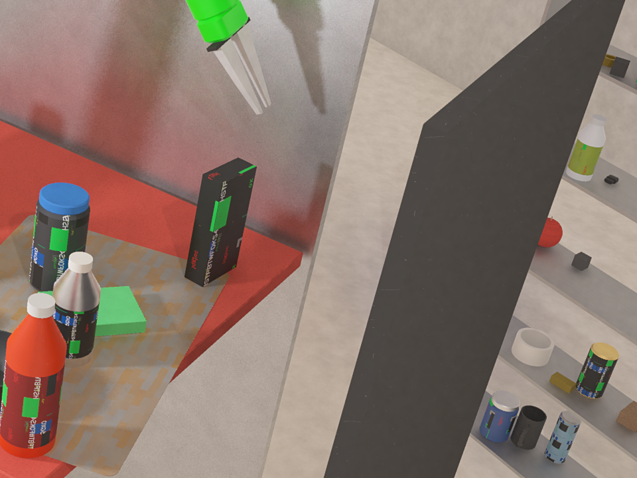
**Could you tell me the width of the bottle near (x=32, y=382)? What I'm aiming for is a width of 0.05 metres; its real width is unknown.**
0.07 metres

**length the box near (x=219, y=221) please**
0.19 metres

